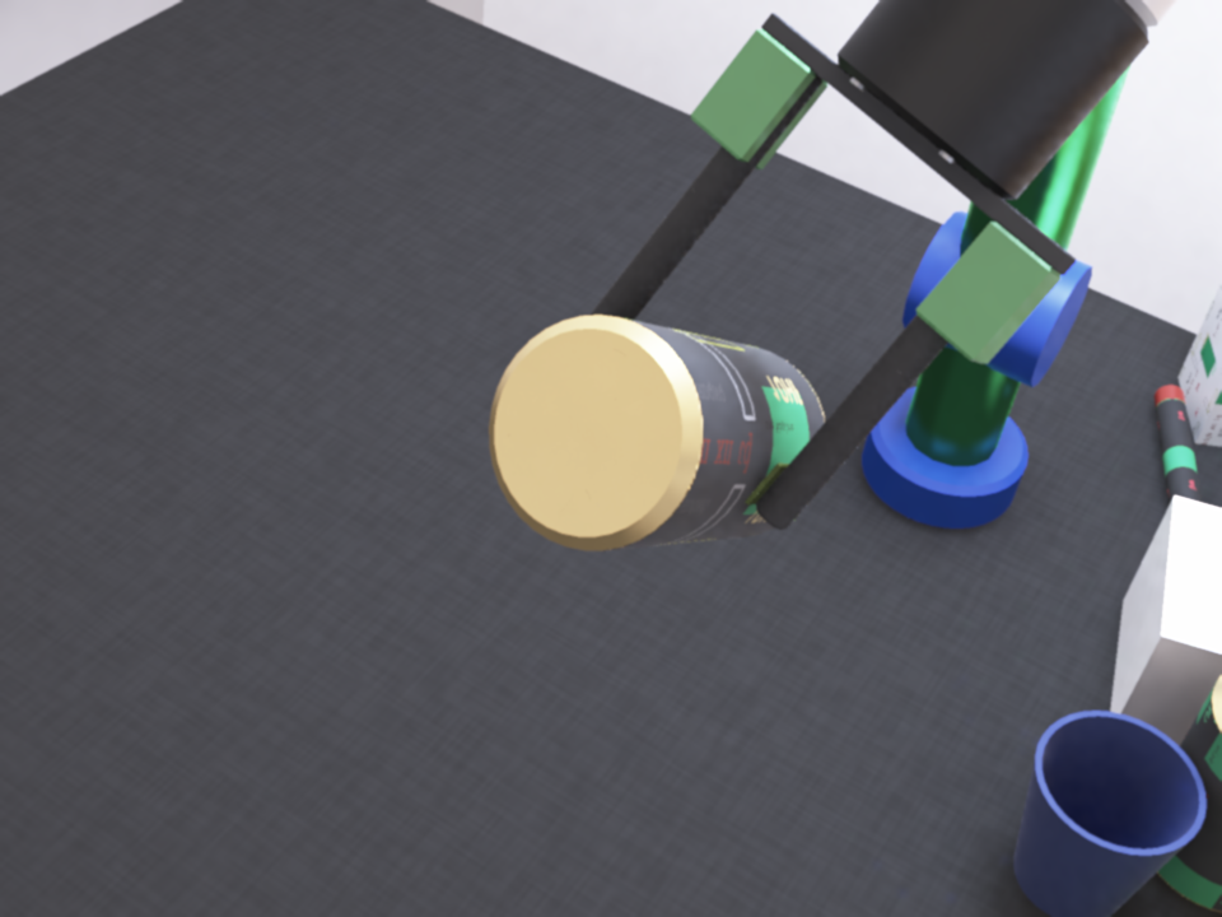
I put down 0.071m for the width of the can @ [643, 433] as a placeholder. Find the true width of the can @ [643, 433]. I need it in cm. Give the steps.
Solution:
Depth ≈ 45.3 cm
Edge pixels: (629, 548), (676, 330)
Size in pixels = √((676 - 629)² + (548 - 330)²) = 223 px
Focal length ≈ 1620 px
Actual size = depth · size in pixels / focal length = 45.3 · 223 / 1620 = 6.2 cm
